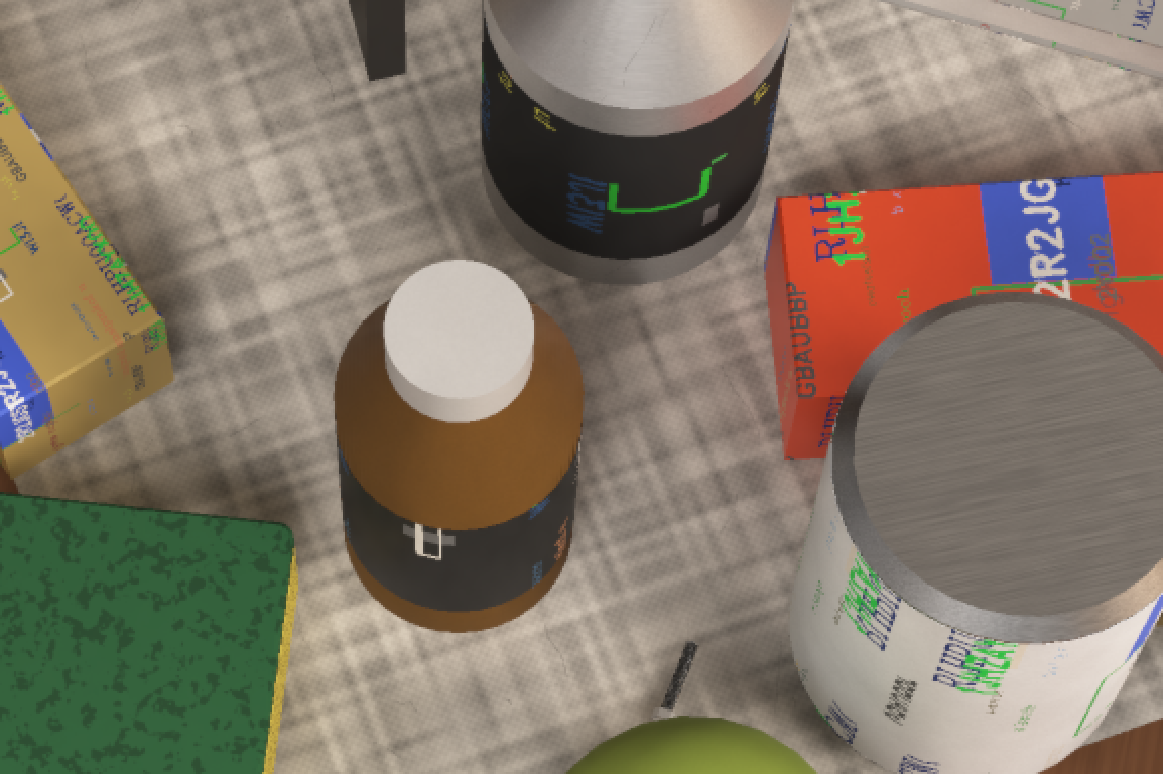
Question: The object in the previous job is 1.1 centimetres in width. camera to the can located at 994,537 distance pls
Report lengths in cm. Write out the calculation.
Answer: Actual size ≈ 7.1 cm
Edge pixels: (827, 451), (1152, 626)
Apparent size = √((1152 − 827)² + (626 − 451)²) = 369 px
Focal length ≈ 3860 px
Distance = focal length × actual size / apparent size = 3860 × 7.1 / 369 = 74.3 cm
